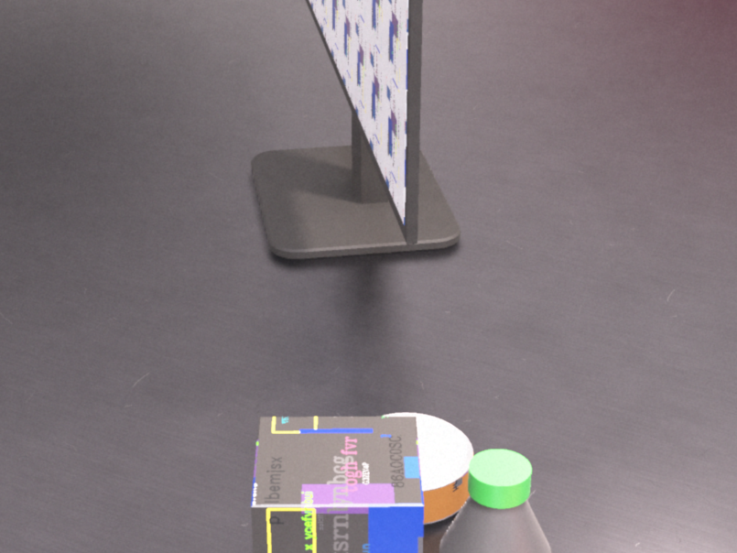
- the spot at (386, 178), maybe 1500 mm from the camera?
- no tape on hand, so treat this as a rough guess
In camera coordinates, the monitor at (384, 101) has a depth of 1075 mm.
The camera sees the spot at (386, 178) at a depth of 1089 mm.
